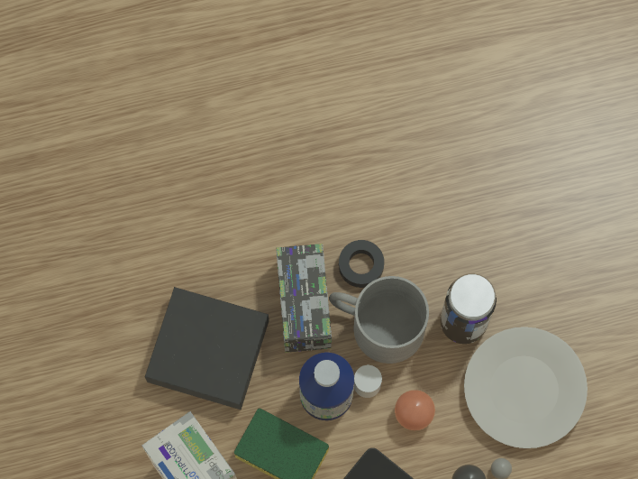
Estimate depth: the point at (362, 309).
Depth: 7.6 ft.
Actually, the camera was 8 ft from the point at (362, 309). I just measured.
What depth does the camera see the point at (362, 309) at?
The stated value is 8 ft.
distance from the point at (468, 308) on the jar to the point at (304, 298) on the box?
0.7 ft
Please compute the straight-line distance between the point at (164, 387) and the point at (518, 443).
It comes to 1.6 ft.
